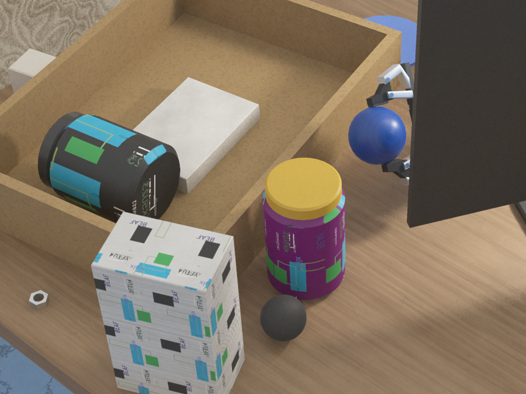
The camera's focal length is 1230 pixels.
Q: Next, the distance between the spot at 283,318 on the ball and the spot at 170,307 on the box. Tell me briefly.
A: Around 14.6 cm.
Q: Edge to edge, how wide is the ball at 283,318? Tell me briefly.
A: Roughly 4.2 cm.
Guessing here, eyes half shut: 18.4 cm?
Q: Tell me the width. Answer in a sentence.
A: It's about 4.2 cm across.
